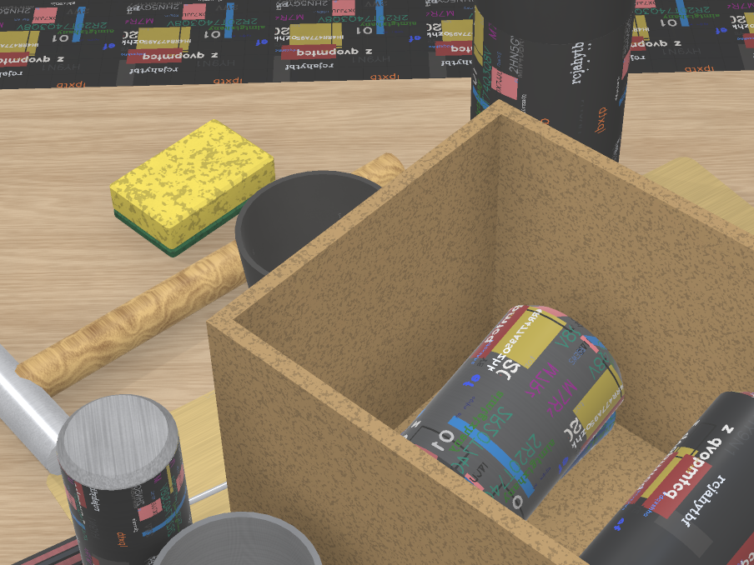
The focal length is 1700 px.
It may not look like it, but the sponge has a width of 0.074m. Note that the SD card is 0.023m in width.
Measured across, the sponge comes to 0.074m.
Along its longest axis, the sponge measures 0.113m.
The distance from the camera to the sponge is 1.259m.
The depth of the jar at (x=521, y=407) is 0.921m.
